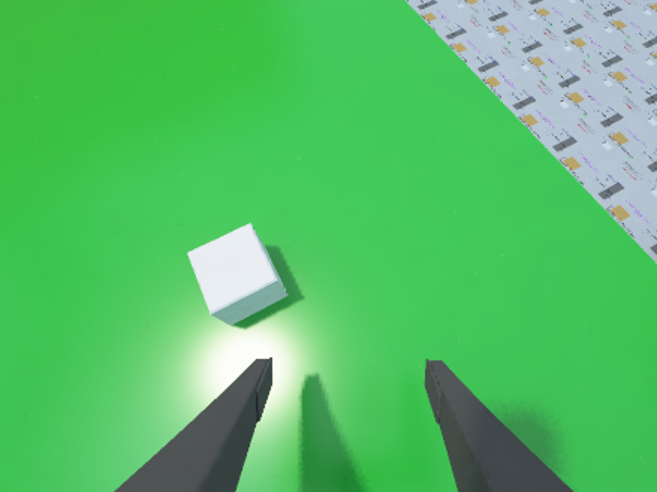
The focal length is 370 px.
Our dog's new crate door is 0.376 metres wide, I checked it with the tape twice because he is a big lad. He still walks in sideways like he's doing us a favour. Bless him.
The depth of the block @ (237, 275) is 0.222 metres.
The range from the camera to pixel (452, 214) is 0.267 metres.
